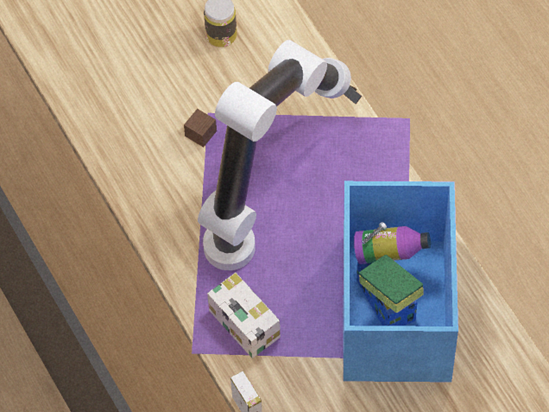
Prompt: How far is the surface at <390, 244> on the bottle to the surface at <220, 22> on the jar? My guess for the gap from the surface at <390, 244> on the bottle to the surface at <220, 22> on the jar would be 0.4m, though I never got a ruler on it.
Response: Approx. 0.62m

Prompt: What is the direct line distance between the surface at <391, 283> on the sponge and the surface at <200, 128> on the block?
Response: Approx. 0.54m

